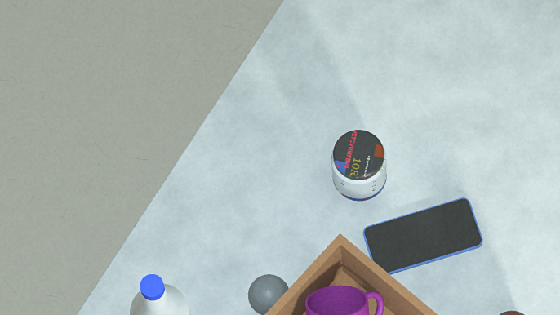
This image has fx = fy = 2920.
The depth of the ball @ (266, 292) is 3.9 meters.
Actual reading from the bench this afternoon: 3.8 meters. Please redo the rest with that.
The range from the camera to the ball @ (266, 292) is 3.8 meters.
